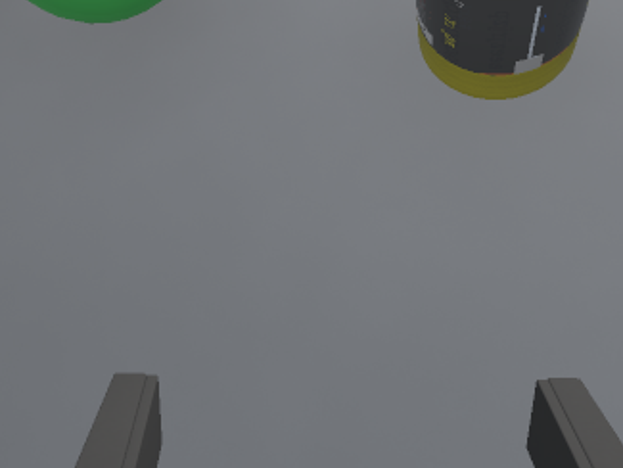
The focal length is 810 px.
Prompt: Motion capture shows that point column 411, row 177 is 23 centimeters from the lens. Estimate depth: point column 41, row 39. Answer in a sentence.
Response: Measured from the camera, point column 41, row 39 is 26.4 centimeters away.

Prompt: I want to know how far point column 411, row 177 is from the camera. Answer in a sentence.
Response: Seen from the camera, point column 411, row 177 lies at a depth of 23 centimeters.

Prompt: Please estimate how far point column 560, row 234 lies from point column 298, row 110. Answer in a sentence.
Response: Measured point to point, point column 560, row 234 and point column 298, row 110 are 8.3 centimeters apart.

